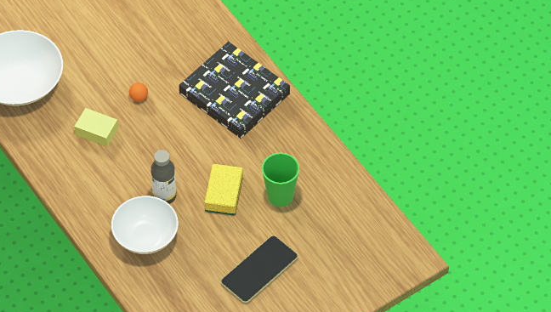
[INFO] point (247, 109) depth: 15 ft
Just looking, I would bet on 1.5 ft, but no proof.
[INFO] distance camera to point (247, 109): 15 ft
